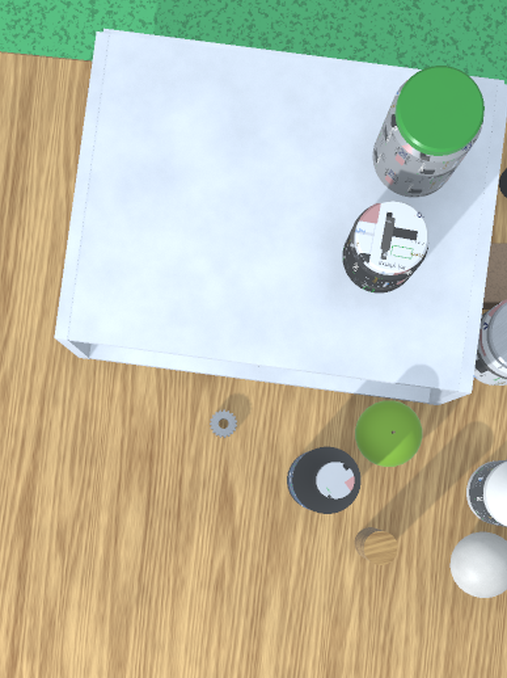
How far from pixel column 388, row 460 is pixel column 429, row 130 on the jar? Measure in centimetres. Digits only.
36.3
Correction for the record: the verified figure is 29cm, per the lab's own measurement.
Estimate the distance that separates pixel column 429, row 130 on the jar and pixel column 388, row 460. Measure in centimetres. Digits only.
29
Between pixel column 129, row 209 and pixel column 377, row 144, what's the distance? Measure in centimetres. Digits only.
17.6
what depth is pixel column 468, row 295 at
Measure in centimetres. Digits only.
86
